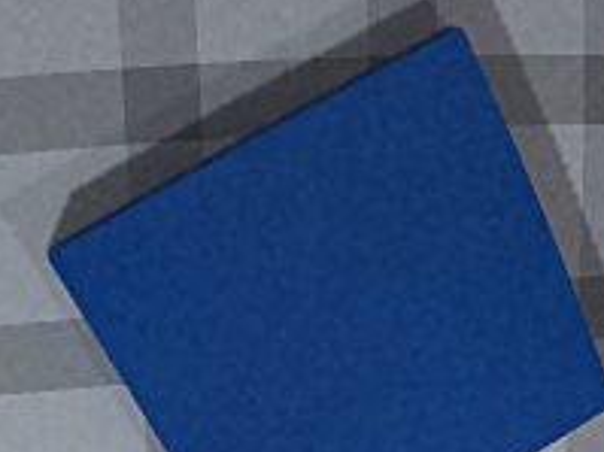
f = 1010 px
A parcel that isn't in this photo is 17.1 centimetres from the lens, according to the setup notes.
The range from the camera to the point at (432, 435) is 22.5 centimetres.
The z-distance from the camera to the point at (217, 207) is 20.3 centimetres.
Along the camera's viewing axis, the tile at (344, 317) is 21.4 centimetres out.
